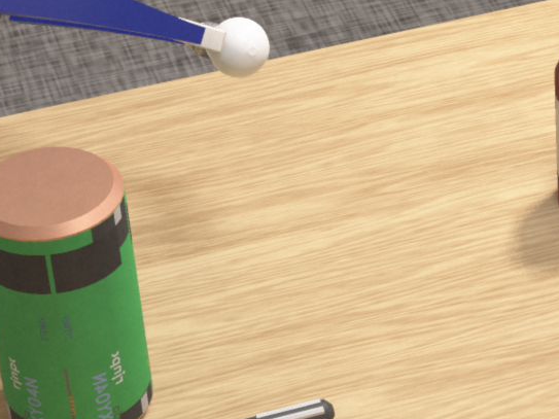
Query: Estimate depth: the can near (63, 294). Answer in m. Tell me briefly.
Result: Relative to the camera, the can near (63, 294) sits at a depth of 1.22 meters.
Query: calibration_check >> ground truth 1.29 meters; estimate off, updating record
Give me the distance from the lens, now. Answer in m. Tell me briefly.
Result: The can near (63, 294) has a depth from the camera of 1.29 meters.
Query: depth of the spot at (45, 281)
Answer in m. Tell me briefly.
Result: The z-distance from the camera to the spot at (45, 281) is 1.28 meters.
